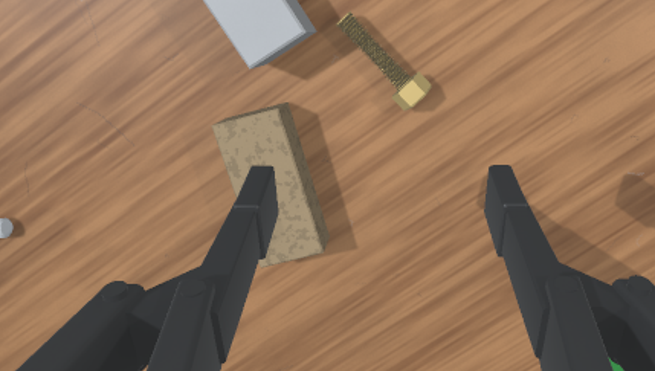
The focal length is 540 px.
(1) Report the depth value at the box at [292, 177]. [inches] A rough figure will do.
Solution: 10
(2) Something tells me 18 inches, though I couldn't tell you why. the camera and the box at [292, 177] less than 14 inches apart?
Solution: Yes
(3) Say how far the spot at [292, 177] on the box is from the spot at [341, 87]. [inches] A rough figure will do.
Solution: 2
